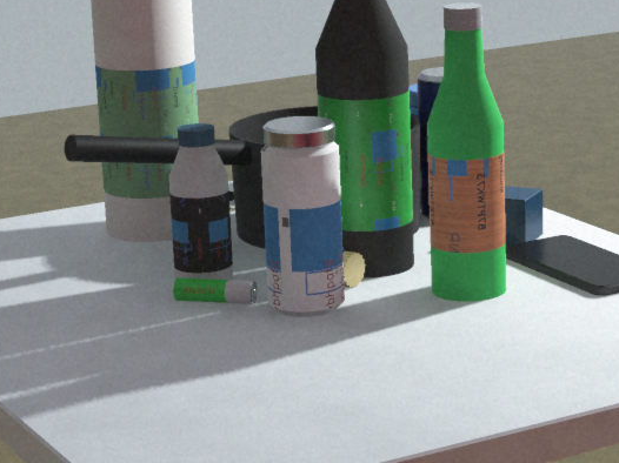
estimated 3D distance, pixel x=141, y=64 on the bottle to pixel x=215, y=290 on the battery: 25 centimeters
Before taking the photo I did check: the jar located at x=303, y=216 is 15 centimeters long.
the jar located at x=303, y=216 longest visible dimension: 15 centimeters
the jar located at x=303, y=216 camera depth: 149 centimeters
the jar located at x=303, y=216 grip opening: 6 centimeters
